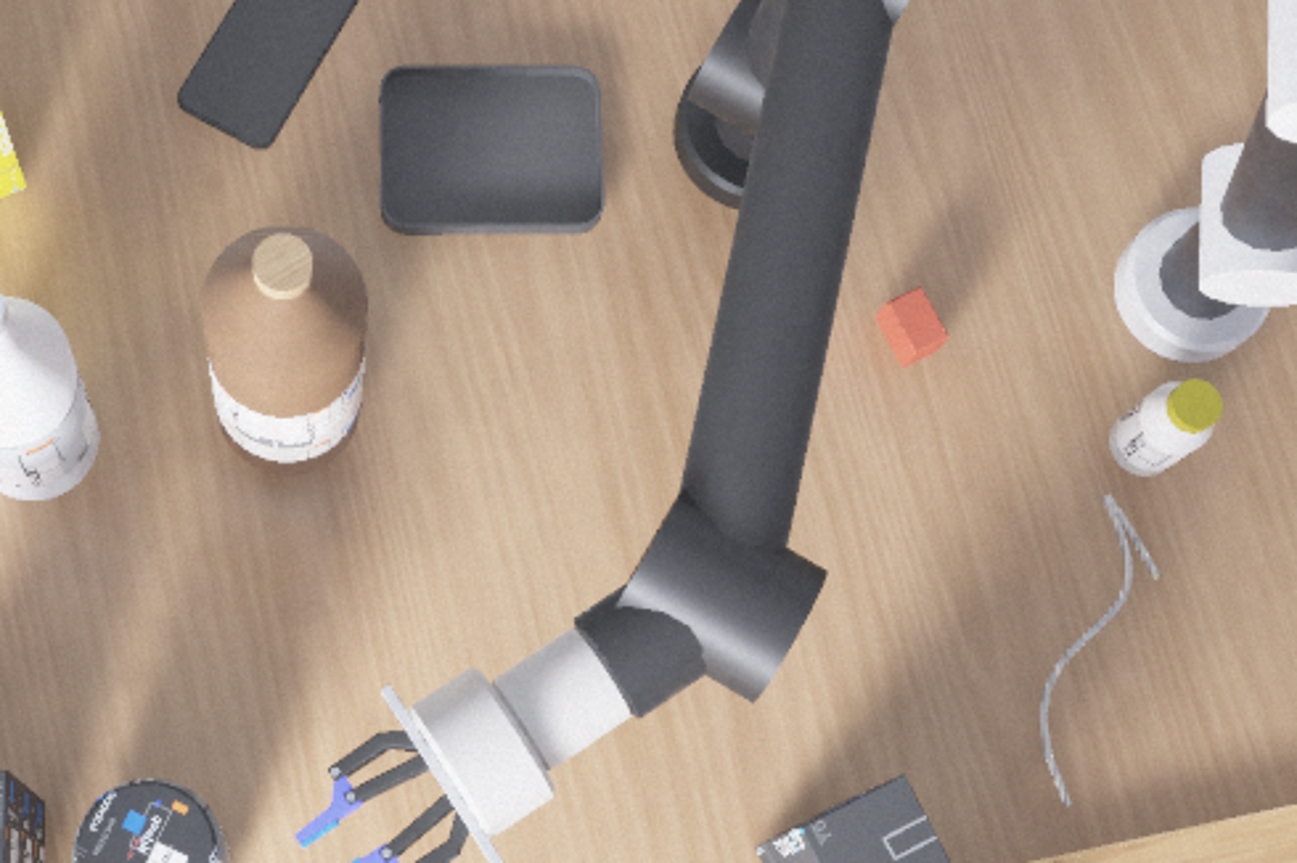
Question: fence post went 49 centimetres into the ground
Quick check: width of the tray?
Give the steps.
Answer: Distance from the camera ~ 165.8 cm
Endpoints: (379, 150), (602, 150)
Apparent span = 602 - 379 = 223 px
Focal length ~ 2610 px
True span = distance from the camera * apparent span / focal length = 165.8 * 223 / 2610 = 14.2 cm
